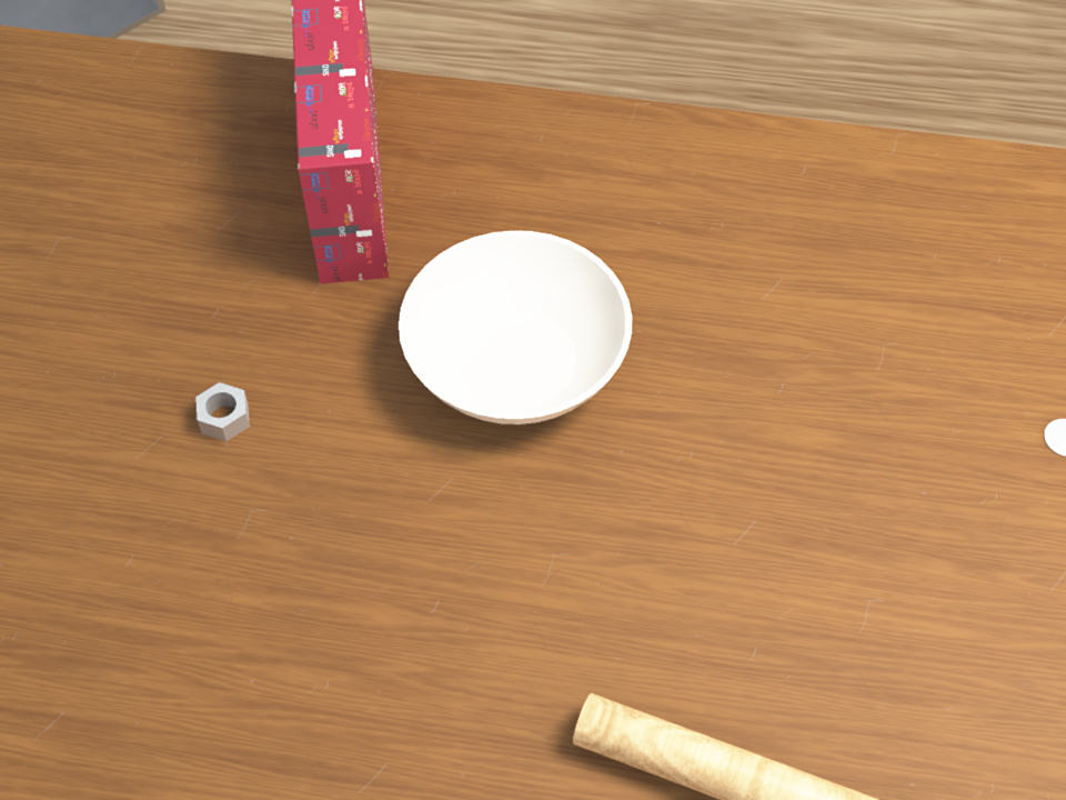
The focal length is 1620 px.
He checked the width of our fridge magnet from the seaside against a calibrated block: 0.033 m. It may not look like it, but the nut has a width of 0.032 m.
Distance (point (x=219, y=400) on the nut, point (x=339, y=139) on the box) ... 0.183 m
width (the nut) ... 0.032 m
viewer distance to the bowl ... 1.068 m
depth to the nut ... 1.035 m
